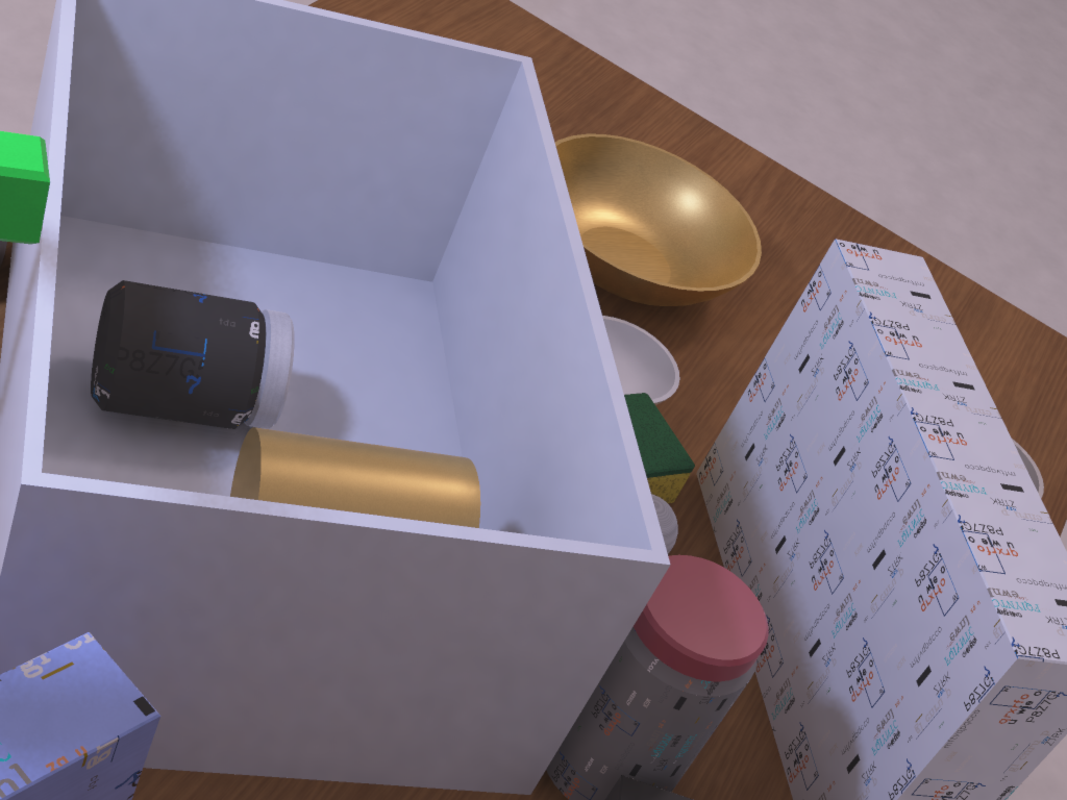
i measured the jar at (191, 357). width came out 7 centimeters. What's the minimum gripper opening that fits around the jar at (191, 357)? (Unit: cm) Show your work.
True span ≈ 7.0 cm (your figure)
No estimate is needed, so the answer is 7.0 cm.
